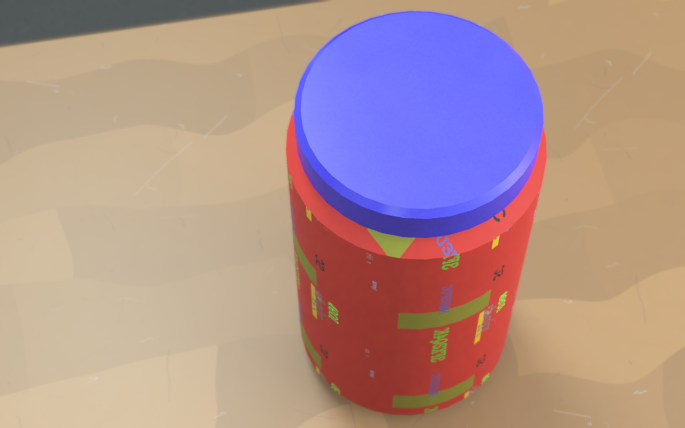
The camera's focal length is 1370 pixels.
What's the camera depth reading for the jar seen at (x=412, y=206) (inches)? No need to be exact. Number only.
15
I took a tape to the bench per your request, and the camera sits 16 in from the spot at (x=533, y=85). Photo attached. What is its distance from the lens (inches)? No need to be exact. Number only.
16
